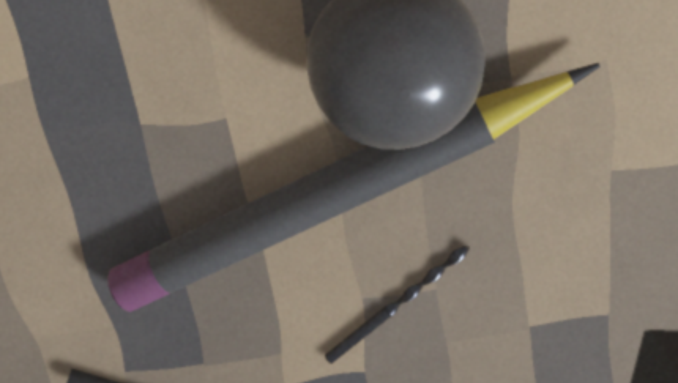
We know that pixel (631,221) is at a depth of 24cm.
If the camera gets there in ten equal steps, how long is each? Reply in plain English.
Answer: That would be 2.4cm.
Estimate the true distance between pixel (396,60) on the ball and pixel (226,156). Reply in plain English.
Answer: In the real scene, pixel (396,60) on the ball and pixel (226,156) are separated by 6.6cm, point to point.
